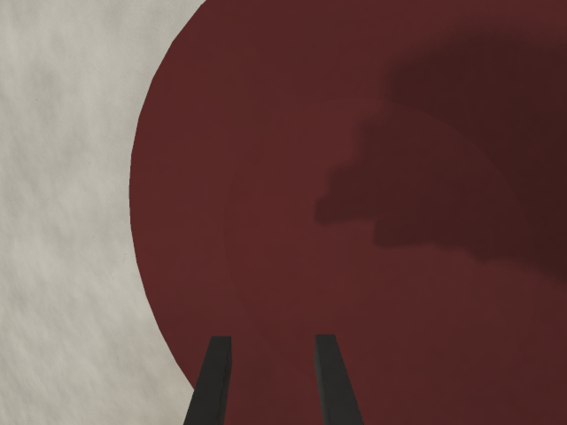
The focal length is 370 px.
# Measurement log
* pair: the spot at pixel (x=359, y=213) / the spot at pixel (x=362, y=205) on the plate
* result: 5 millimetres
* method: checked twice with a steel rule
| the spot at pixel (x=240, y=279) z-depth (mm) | 258 |
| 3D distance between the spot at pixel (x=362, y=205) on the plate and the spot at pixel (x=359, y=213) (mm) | 5 |
